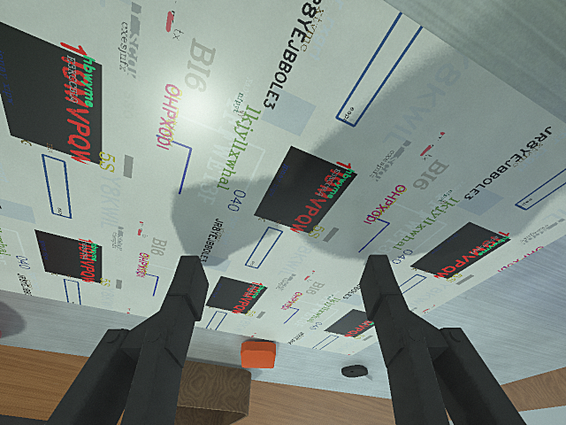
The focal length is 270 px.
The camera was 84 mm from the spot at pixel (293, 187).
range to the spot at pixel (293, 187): 84 mm
